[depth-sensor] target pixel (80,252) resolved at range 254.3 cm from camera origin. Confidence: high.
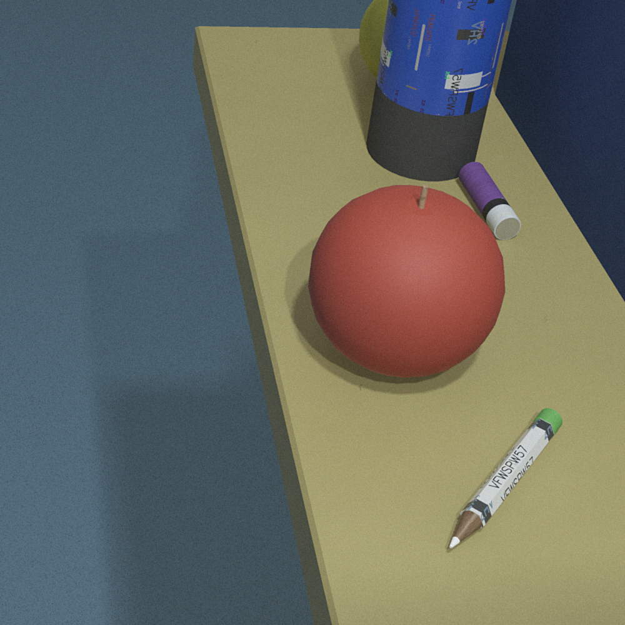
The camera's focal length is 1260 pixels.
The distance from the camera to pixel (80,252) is 254.3 cm.
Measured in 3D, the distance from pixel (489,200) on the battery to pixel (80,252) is 183.2 cm.
